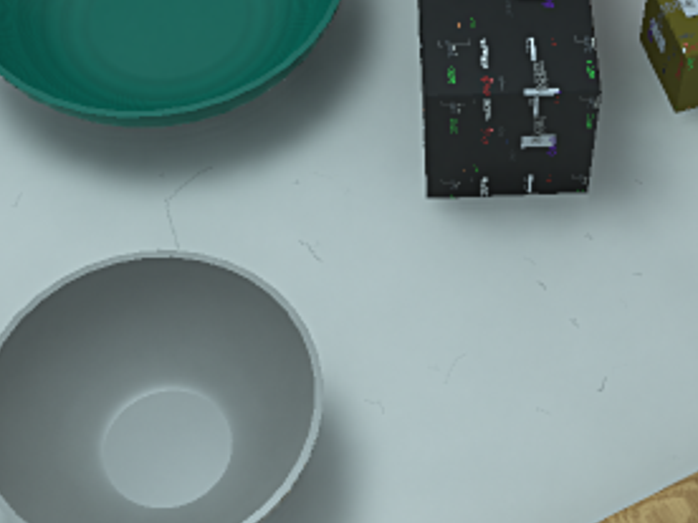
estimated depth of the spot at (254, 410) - 59 centimeters.
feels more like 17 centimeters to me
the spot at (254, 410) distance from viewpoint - 59 centimeters.
